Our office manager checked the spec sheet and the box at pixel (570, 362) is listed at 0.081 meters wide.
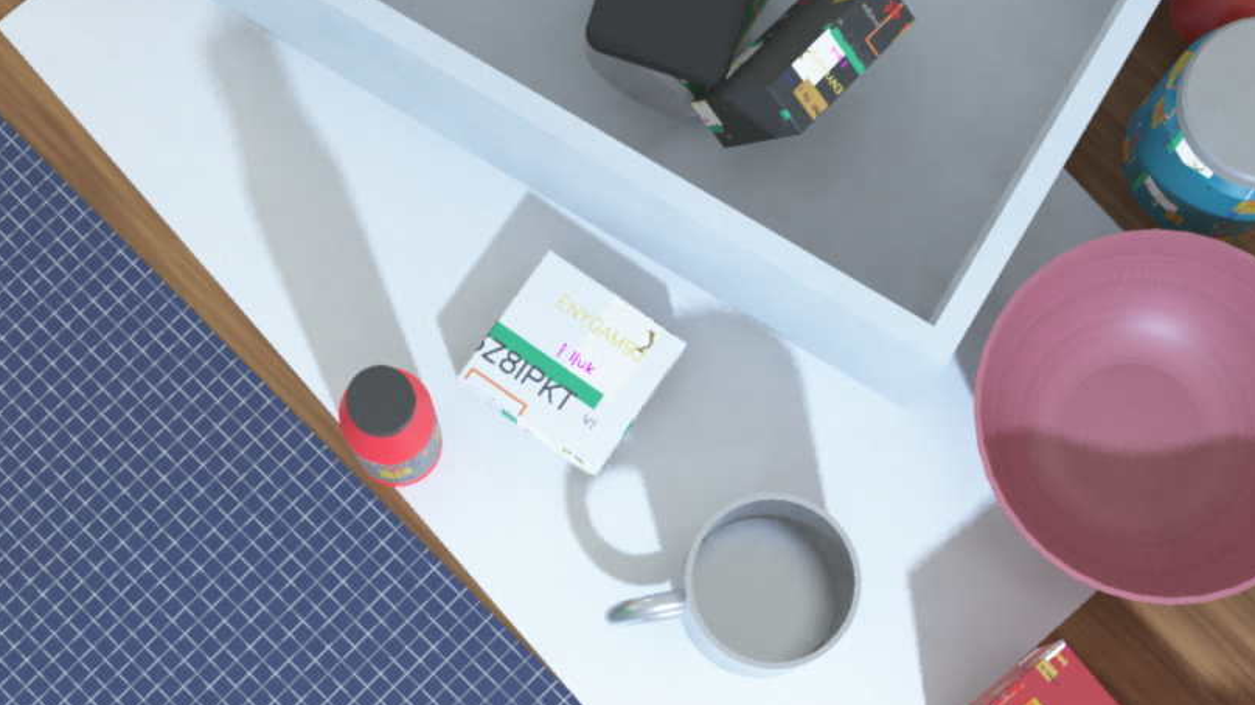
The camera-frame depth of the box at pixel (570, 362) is 1.167 meters.
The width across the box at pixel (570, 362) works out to 0.081 meters.
